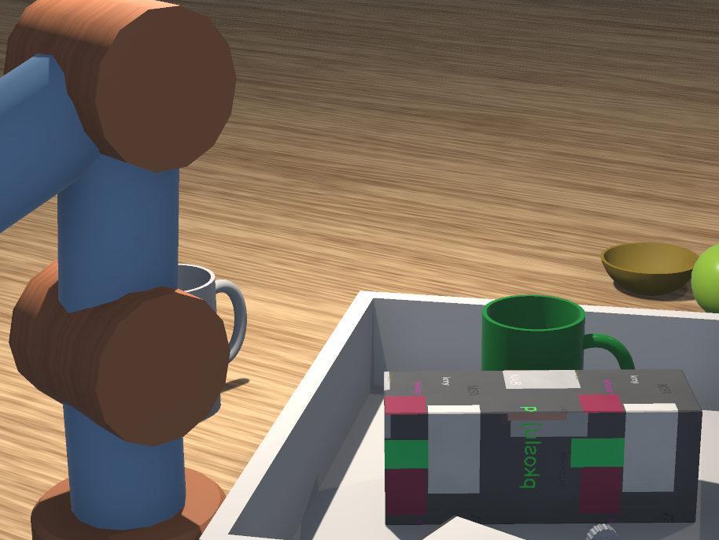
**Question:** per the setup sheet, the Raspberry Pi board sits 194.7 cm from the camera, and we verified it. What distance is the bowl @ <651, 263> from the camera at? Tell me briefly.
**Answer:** Close to 142.3 cm.

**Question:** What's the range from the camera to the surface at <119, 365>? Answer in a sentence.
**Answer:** That's 85.1 cm.

